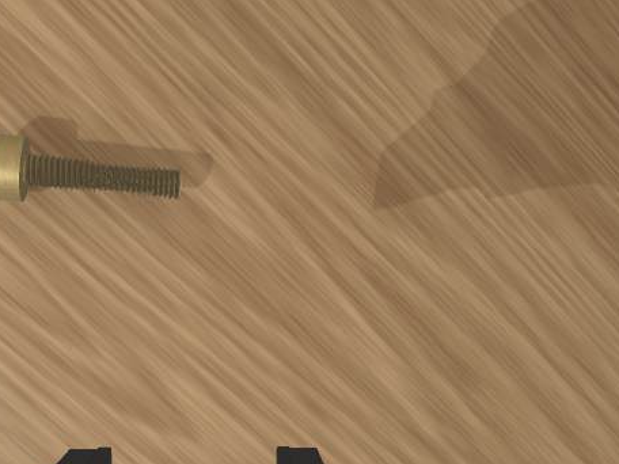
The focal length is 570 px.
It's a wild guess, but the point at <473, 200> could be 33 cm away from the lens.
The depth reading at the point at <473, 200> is 27 cm.
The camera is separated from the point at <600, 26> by 30 cm.
